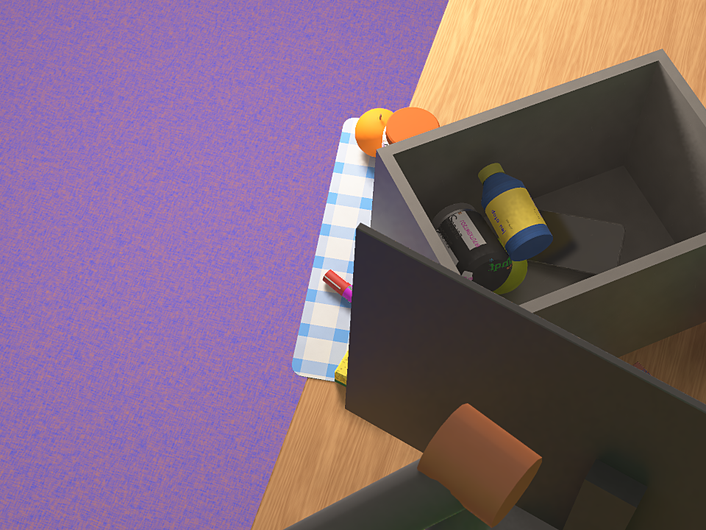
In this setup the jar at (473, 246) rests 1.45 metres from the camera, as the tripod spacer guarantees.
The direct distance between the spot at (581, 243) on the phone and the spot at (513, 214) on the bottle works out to 0.14 metres.
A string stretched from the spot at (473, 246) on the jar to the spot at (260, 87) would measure 1.2 metres.
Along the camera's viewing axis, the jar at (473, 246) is 1.45 metres out.
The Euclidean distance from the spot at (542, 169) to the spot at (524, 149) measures 0.06 metres.
